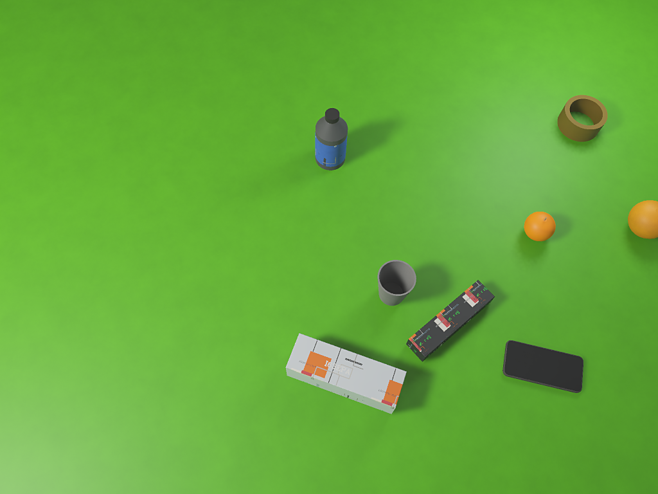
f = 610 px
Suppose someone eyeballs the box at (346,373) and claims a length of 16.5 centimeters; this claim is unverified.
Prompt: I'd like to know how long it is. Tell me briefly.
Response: About 21 centimeters.

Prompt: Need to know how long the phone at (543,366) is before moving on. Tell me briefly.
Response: close to 15.1 centimeters

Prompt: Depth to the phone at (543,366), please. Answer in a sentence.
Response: That's 117.8 centimeters.

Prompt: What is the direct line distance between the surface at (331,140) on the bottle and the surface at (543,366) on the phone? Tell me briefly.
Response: 61.9 centimeters or so.

